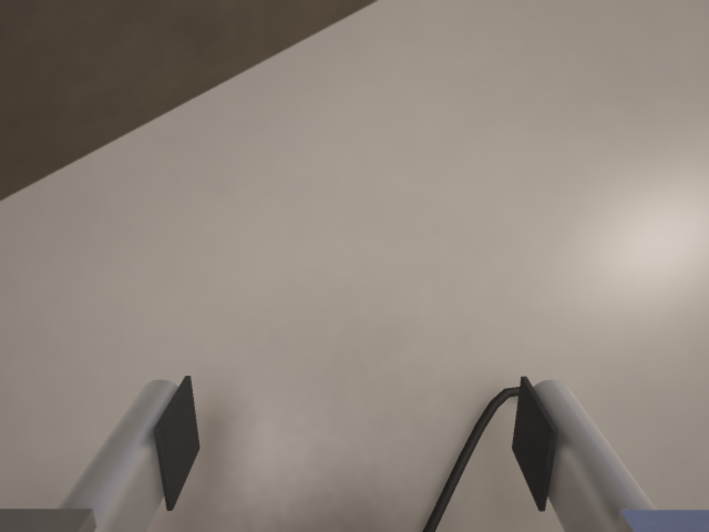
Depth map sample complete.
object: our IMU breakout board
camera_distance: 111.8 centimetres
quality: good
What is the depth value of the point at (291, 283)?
18.4 centimetres.

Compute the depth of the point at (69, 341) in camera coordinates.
17 centimetres.

